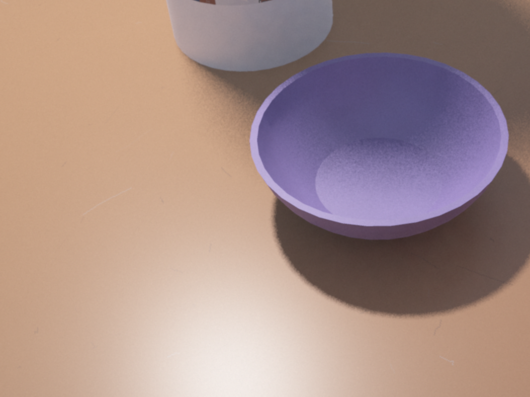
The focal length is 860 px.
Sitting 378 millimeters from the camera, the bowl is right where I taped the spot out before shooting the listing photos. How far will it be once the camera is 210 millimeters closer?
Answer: 168 millimeters
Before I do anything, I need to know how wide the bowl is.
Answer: 100 millimeters
